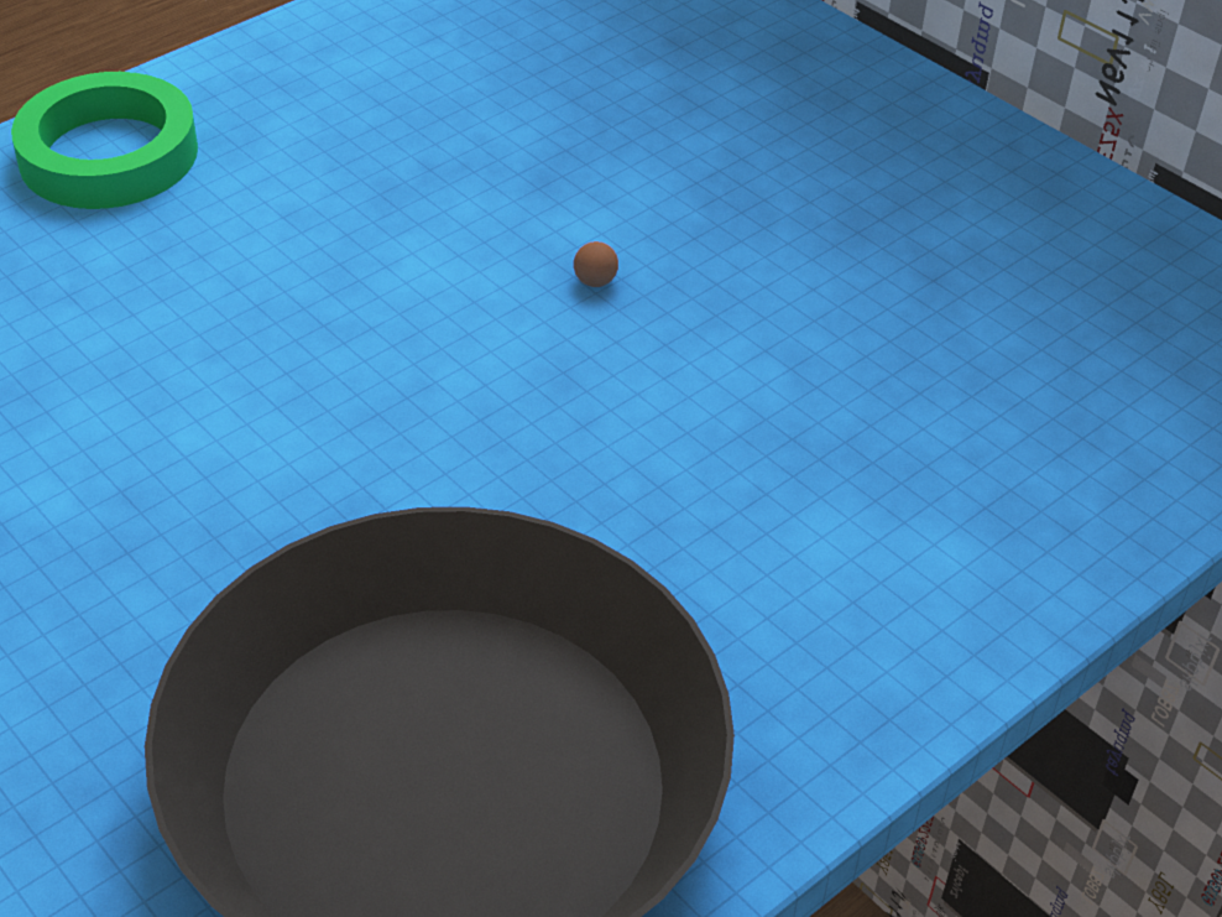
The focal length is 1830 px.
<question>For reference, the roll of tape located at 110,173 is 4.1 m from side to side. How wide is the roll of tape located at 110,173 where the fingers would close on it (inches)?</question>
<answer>About 4.1 inches, going by the photo. Is 4.1 m a typo?</answer>
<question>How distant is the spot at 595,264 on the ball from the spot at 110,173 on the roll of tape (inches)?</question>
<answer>11.4 inches</answer>
